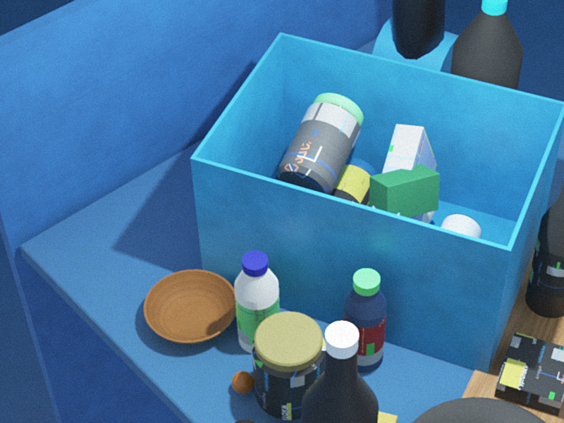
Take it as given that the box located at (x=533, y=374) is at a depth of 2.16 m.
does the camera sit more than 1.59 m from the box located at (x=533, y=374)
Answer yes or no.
Yes
